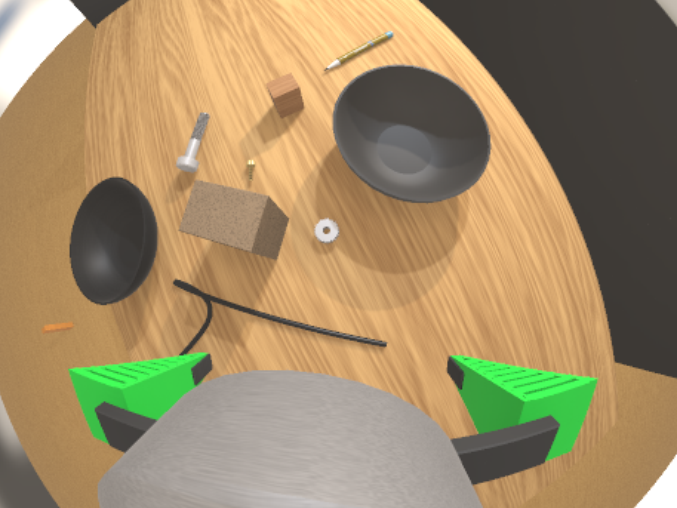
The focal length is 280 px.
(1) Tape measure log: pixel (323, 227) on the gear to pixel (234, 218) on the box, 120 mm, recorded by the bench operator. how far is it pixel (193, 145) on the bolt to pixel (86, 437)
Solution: 2806 mm
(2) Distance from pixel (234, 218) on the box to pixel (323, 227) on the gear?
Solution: 120 mm
